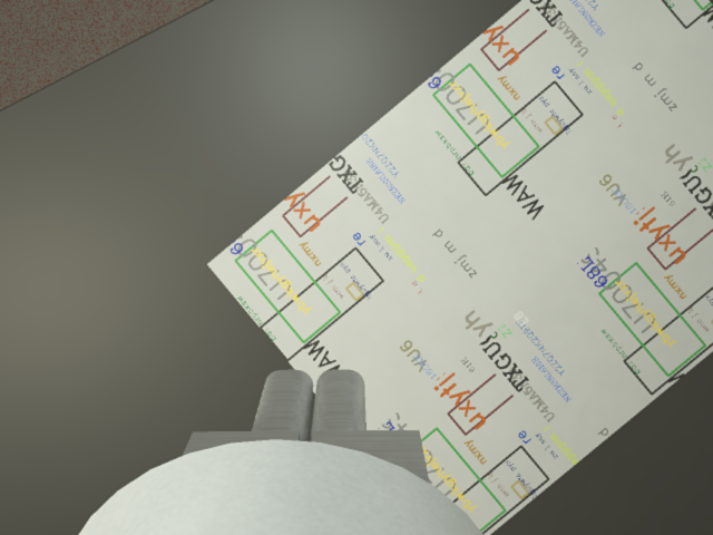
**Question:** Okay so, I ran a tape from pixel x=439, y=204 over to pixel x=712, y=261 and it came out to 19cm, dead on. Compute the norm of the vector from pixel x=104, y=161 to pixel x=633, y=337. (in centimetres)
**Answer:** 38.3cm.

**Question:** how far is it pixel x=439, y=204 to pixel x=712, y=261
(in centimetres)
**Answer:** 19cm.

